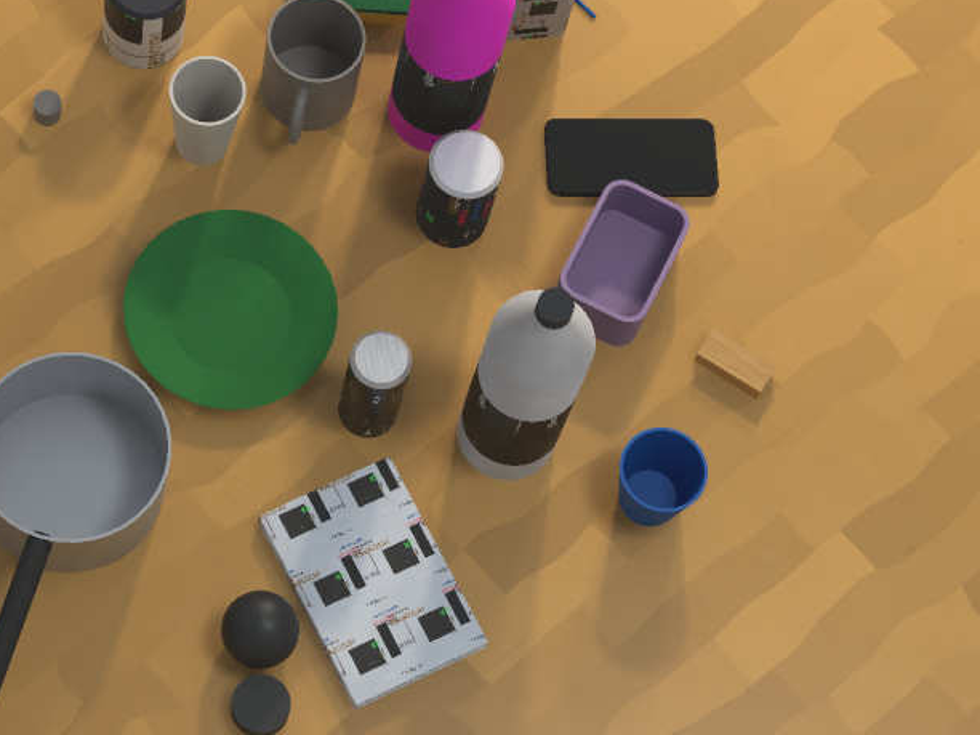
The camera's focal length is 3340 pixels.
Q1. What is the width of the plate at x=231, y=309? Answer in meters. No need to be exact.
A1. About 0.2 m

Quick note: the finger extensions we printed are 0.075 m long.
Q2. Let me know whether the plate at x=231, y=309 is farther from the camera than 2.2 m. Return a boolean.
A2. True

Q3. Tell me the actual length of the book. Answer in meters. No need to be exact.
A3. About 0.2 m

